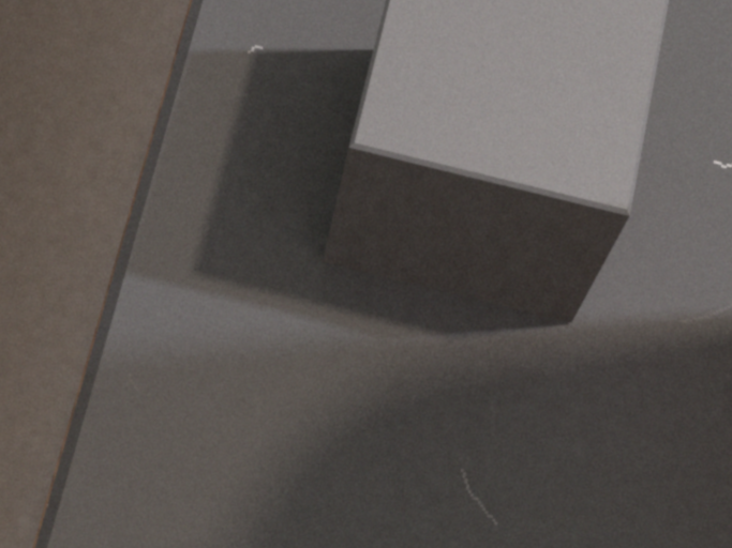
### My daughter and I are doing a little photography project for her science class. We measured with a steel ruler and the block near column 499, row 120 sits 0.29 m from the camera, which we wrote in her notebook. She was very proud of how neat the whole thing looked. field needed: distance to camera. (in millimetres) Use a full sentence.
The block near column 499, row 120 is at a depth of 290 millimetres.

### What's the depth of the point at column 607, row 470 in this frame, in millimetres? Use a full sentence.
Seen from the camera, the point at column 607, row 470 lies at a depth of 314 millimetres.

